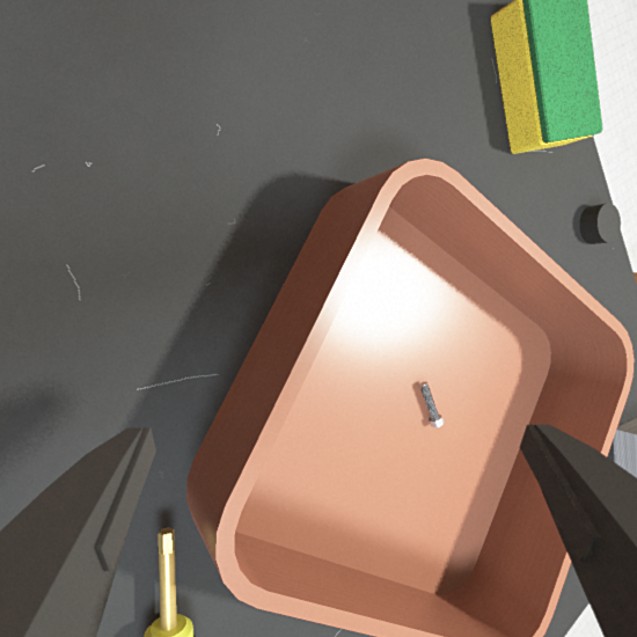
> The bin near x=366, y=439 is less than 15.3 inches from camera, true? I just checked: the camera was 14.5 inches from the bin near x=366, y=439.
Yes.
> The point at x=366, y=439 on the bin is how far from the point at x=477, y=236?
7.1 inches.
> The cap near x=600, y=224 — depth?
18.5 inches.
